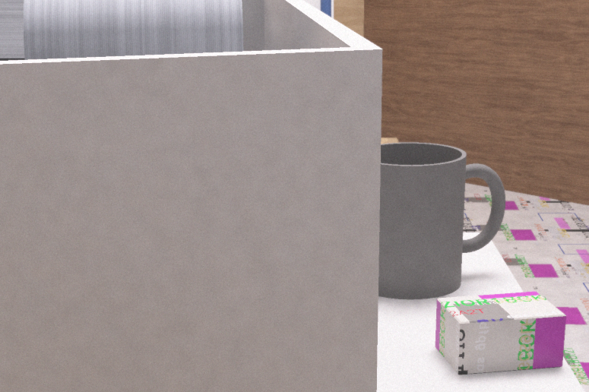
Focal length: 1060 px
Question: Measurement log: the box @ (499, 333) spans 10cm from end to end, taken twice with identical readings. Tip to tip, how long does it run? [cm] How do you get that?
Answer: True size: about 10.0 cm (as stated)
So the length is 10.0 cm.
